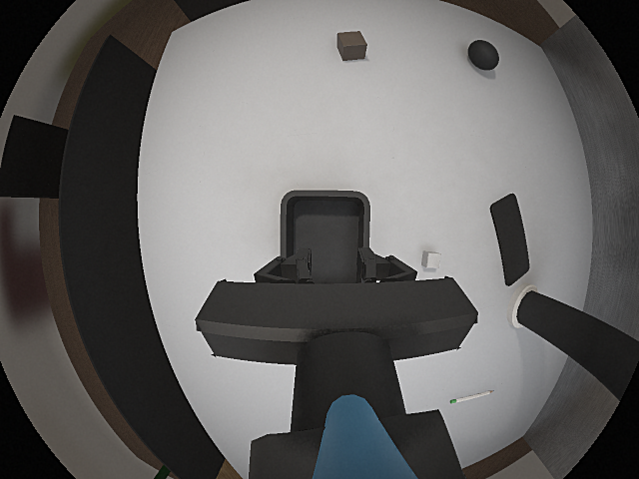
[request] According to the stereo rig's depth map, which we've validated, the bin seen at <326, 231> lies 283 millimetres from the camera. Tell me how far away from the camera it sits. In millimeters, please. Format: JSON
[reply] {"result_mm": 283}
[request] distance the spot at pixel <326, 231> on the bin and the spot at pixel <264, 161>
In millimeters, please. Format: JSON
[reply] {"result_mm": 135}
